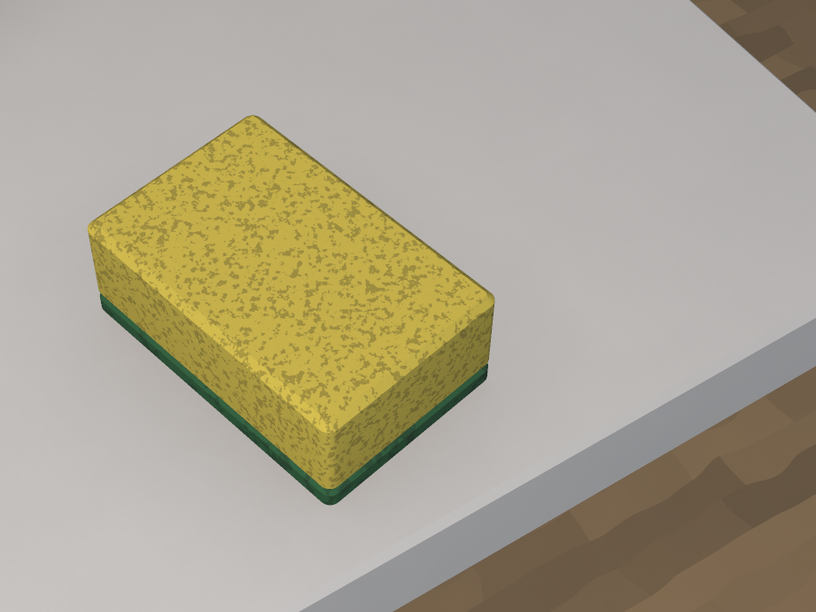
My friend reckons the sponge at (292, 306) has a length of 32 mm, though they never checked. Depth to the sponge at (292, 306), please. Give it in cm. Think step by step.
True size ≈ 9.0 cm
Edge pixels: (156, 177), (434, 422)
Size in the image = √((434 - 156)² + (422 - 177)²) = 371 px
Focal length ≈ 1760 px
Depth = focal length · true size / size in the image = 1760 · 9.0 / 371 = 42.7 cm
